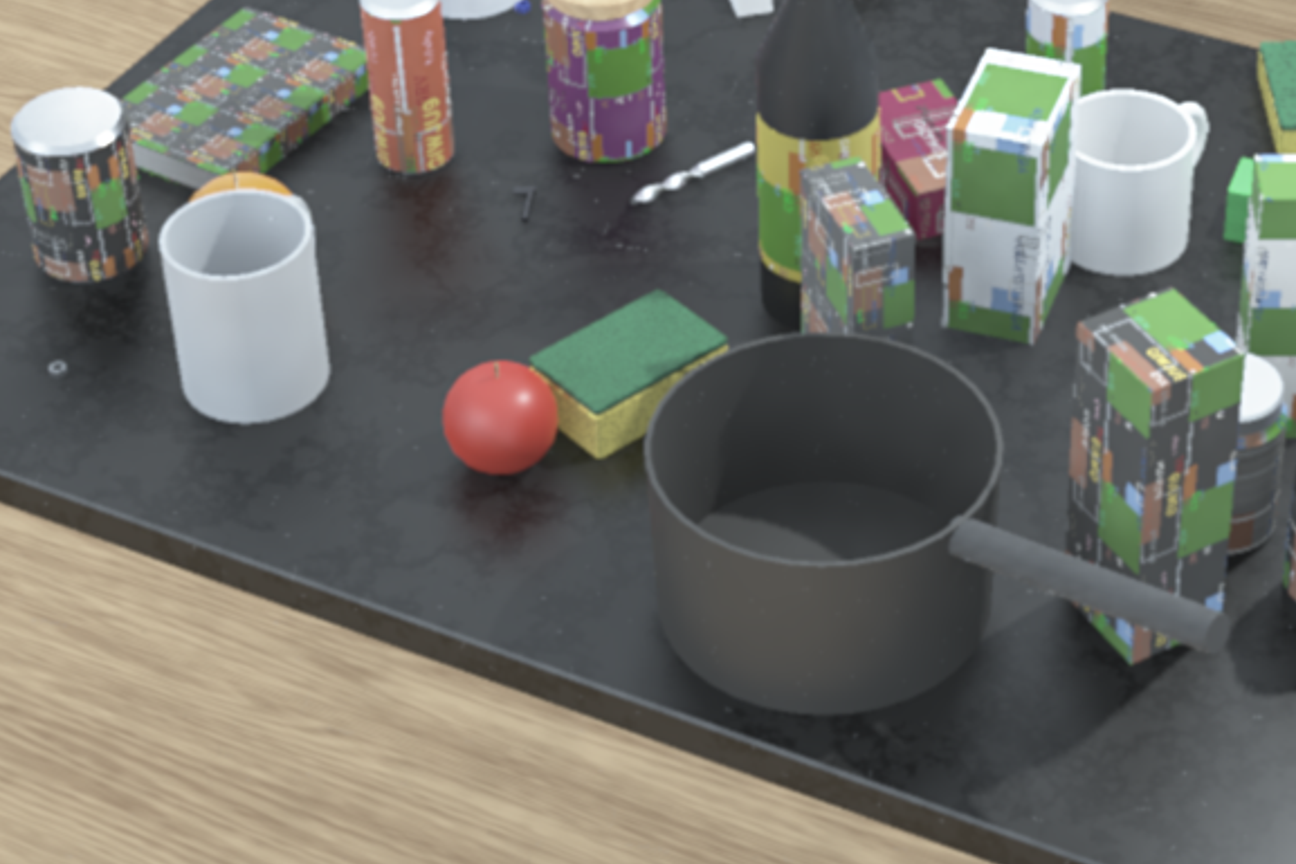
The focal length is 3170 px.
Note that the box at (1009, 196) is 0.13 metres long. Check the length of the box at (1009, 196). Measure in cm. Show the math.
Actual size = 13.0 cm (given)
Answer: 13.0 cm
